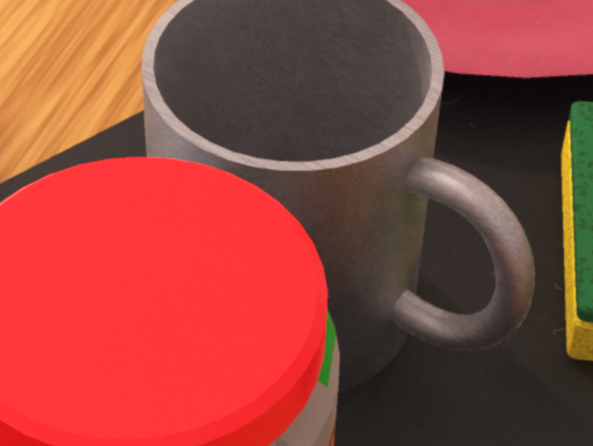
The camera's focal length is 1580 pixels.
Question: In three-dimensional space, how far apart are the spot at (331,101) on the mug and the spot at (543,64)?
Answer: I'd say 9 cm.

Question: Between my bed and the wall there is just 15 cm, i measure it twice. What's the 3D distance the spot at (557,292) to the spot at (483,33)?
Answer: roughly 11 cm

